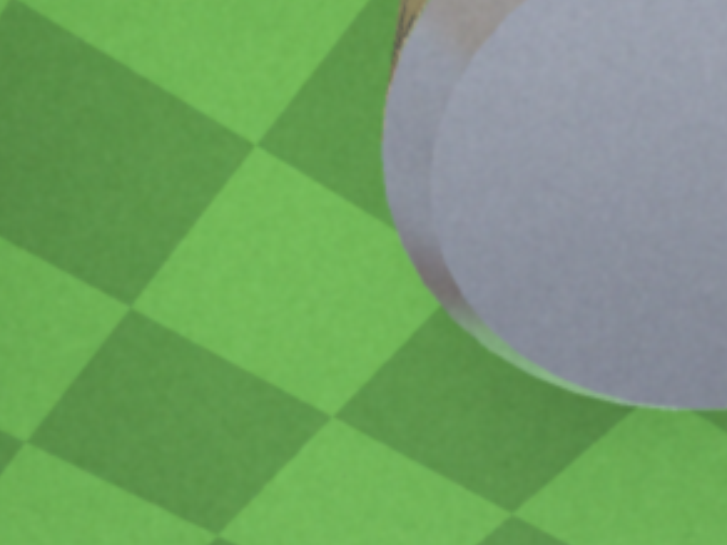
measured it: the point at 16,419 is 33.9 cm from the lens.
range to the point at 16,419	33.9 cm.
